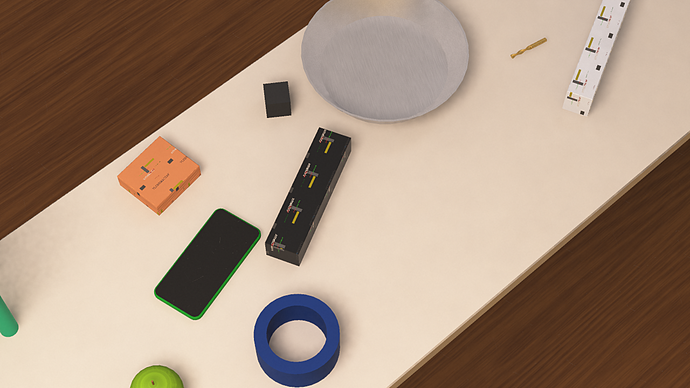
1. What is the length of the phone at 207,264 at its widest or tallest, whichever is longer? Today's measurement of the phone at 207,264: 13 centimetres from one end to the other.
13 centimetres
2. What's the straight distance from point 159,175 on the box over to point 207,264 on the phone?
12 centimetres
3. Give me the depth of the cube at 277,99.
144 centimetres
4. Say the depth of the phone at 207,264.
136 centimetres
